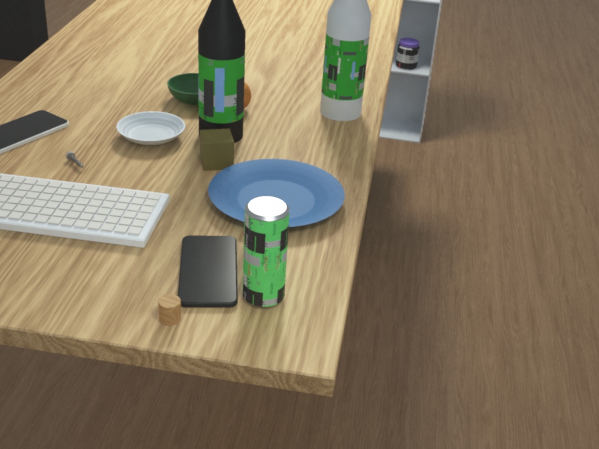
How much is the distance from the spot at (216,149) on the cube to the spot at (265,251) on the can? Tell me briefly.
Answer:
The distance is about 36.8 cm.
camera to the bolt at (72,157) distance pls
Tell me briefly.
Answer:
Estimated at 132.6 cm.
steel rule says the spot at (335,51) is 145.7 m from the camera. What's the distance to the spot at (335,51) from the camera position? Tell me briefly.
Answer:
That 145.7 m doesn't fit this picture. I'd estimate 145.7 cm.
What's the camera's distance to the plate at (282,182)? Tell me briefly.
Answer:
Around 130.8 cm.
